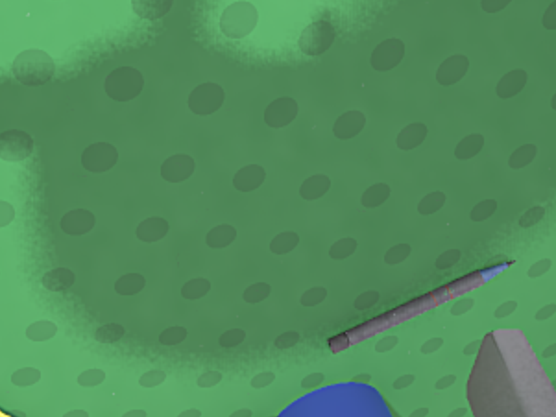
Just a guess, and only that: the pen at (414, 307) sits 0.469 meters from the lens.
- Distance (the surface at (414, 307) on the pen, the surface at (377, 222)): 0.083 meters
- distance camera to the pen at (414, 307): 0.495 meters
